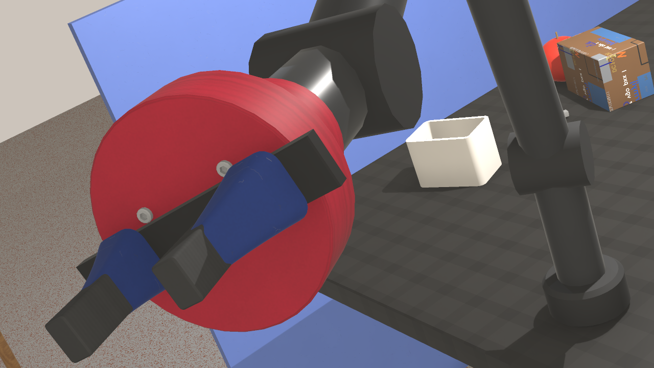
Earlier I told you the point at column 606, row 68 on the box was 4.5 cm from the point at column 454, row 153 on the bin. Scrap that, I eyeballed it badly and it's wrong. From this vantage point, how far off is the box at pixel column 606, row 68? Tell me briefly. Around 110.5 cm.
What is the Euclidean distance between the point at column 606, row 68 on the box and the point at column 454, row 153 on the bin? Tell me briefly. Around 22.8 cm, point to point.
